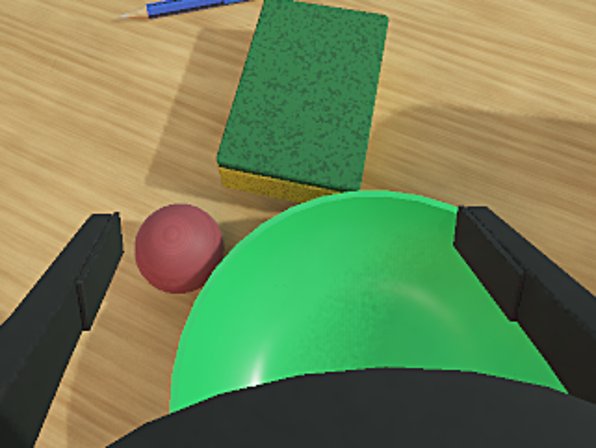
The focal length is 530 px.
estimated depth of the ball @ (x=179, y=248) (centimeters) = 23.5
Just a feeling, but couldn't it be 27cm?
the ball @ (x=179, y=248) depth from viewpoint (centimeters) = 23.5
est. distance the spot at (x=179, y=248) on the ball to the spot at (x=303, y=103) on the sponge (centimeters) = 10
